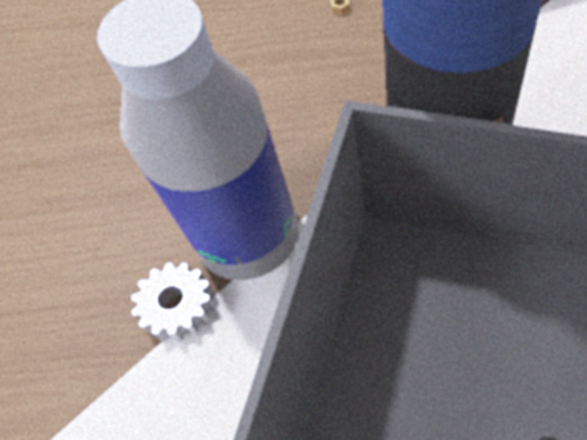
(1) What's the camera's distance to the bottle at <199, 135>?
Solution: 196 mm.
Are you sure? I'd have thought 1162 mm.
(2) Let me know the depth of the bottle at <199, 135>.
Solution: 196 mm.
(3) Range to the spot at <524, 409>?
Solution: 216 mm.
